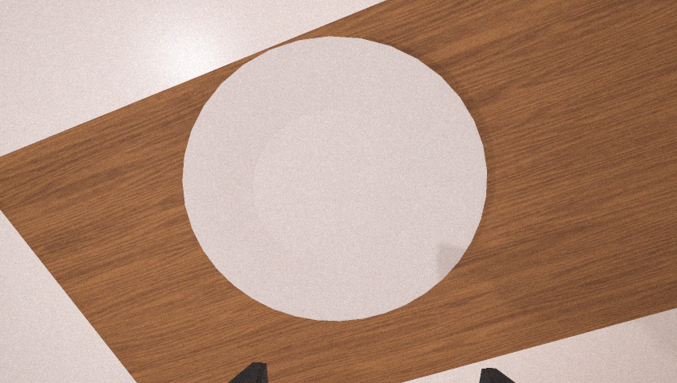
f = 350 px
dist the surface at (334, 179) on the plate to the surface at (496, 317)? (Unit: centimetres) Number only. 22.1
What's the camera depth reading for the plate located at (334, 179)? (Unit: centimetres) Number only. 29
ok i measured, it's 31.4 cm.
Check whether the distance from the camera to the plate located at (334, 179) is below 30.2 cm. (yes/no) no
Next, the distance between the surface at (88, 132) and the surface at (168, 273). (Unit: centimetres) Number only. 15.1
